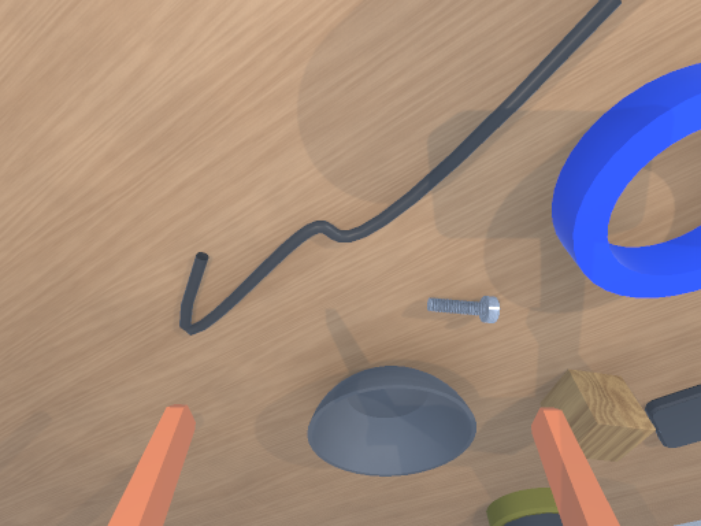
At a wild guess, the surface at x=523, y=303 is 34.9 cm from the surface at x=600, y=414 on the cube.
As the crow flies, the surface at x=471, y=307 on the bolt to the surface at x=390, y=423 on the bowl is 12.9 cm.
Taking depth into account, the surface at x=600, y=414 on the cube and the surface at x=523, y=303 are 8.8 cm apart.
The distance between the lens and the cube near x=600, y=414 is 25 cm.
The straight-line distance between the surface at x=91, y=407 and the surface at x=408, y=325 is 24.3 cm.
